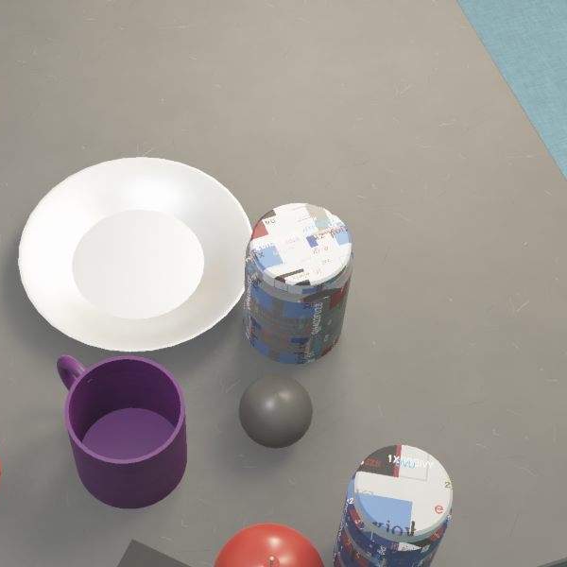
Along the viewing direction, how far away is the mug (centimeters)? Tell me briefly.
It's about 91.8cm away.
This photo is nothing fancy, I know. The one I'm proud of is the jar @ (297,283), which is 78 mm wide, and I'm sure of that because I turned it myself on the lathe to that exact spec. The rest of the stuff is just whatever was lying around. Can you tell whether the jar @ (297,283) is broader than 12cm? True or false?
false
